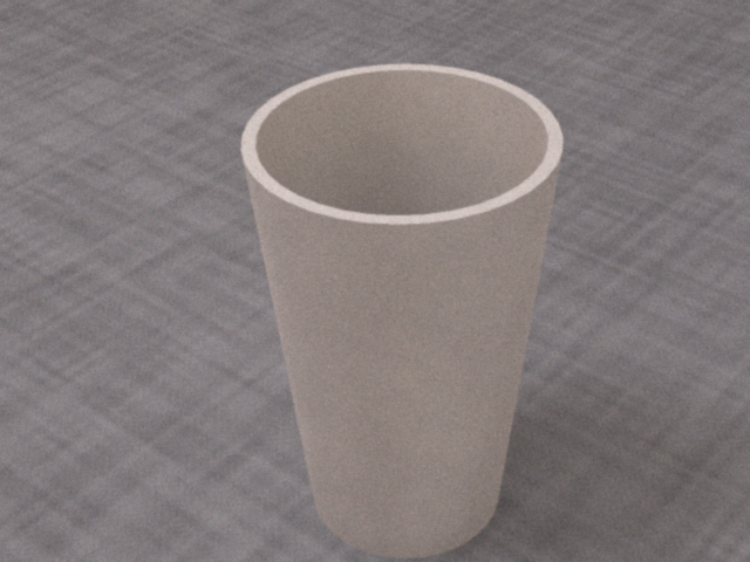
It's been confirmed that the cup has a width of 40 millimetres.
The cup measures 40 millimetres across.
